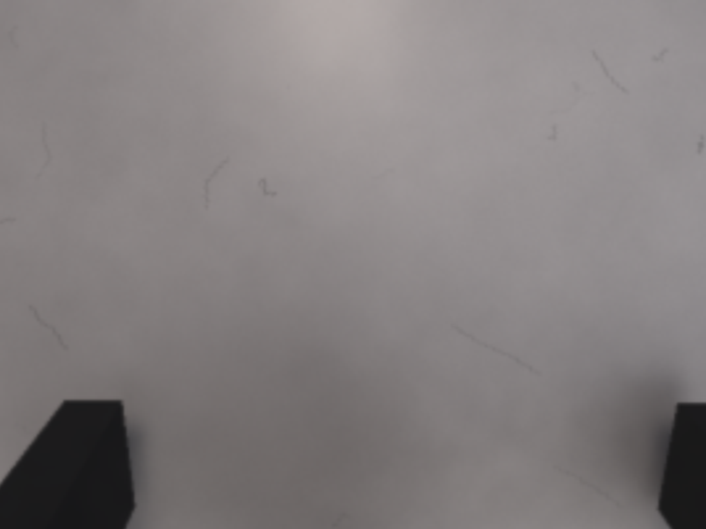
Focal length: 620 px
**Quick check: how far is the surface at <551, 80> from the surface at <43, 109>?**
It's about 10.8 centimetres.

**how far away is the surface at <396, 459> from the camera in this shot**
It's roughly 12.7 centimetres from the lens.

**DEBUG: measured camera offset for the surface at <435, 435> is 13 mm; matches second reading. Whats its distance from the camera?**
Roughly 12.7 centimetres. The 13 mm figure must have the wrong number or unit.

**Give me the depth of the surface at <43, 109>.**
Close to 13 centimetres.

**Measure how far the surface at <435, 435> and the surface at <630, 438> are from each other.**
About 3.8 centimetres.

